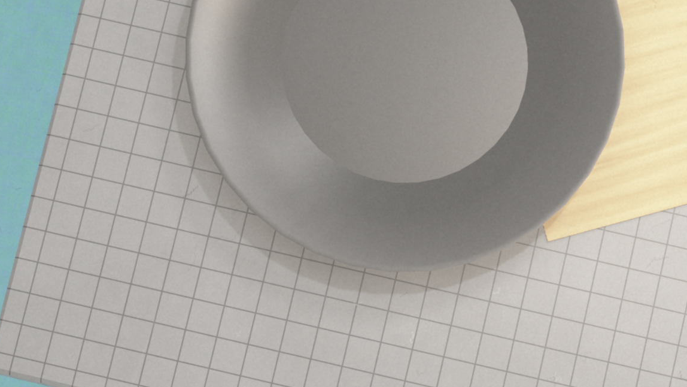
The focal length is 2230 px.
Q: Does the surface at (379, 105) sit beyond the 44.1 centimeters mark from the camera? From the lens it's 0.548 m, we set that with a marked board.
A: Yes.
